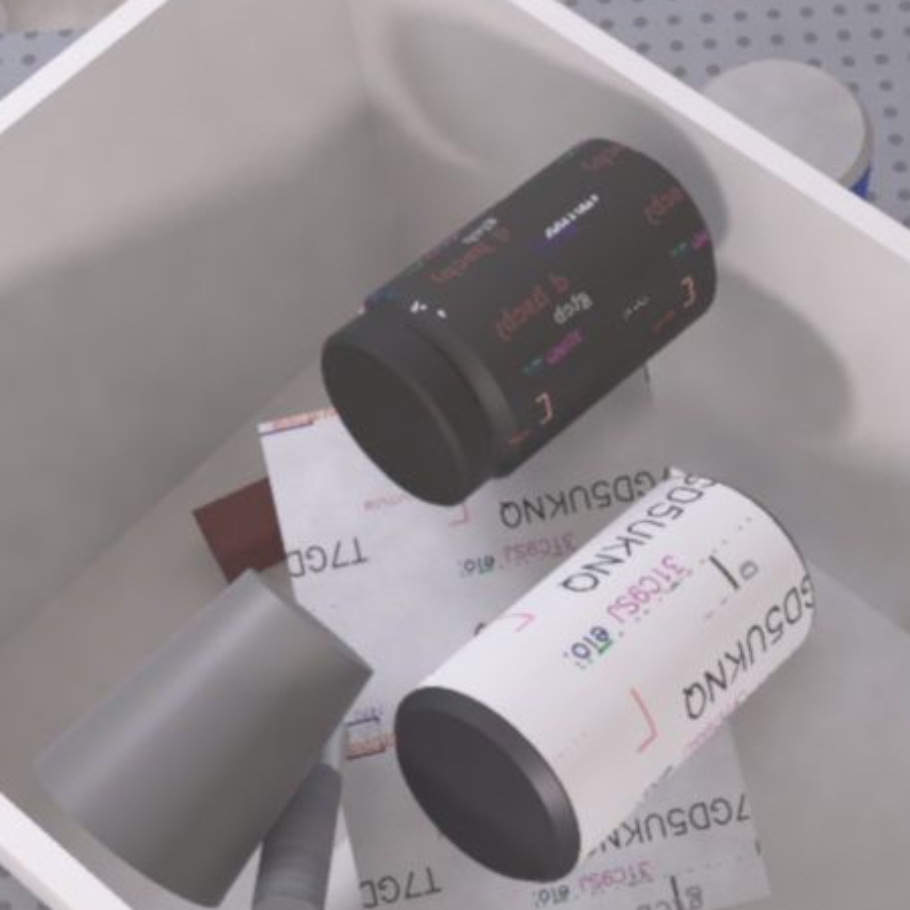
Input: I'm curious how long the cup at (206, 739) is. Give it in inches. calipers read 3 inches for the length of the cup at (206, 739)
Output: 3 inches.
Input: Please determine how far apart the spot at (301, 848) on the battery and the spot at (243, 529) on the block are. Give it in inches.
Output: Roughly 8 inches.
